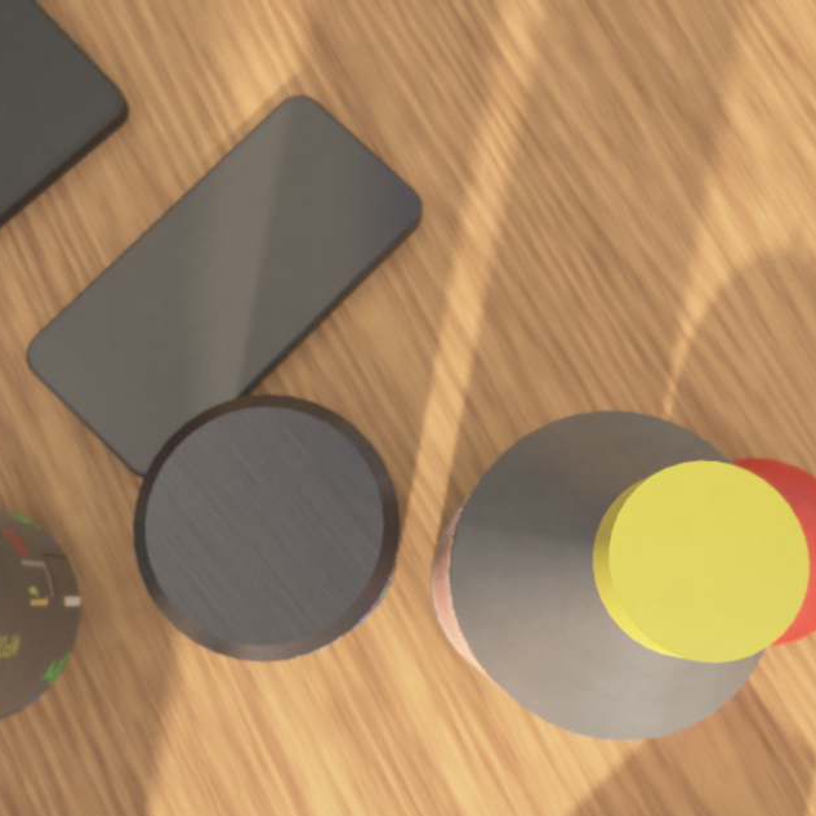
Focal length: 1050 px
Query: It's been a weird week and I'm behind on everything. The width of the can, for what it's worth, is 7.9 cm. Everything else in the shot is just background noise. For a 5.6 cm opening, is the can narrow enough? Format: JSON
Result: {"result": false}
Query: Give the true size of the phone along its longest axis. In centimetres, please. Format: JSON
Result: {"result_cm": 17.7}
